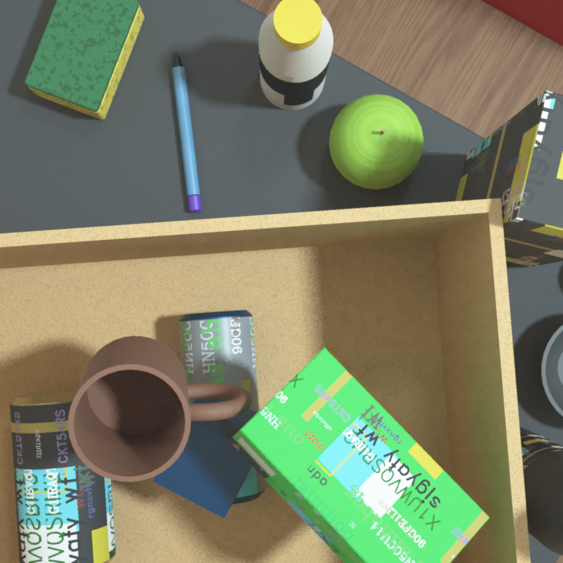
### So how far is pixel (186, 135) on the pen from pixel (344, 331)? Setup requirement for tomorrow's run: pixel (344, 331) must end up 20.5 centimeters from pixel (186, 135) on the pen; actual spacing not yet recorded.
Around 19 centimeters

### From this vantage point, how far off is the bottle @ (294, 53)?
Around 54.7 centimeters

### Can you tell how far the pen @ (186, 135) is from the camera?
Around 64.9 centimeters

